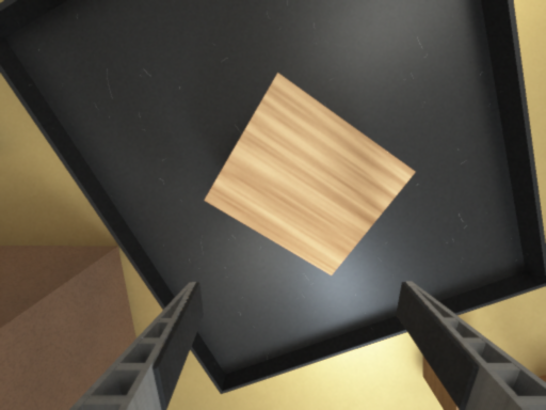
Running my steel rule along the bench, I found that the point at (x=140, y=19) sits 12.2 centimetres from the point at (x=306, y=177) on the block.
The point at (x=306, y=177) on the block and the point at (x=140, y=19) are 12.2 centimetres apart.
